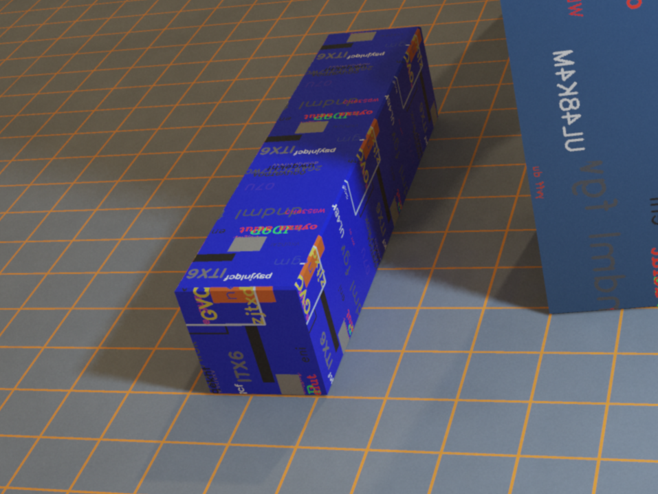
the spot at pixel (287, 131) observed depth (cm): 43.7
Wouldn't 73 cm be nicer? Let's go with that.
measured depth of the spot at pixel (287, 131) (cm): 43.7
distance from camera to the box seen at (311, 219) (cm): 38.4
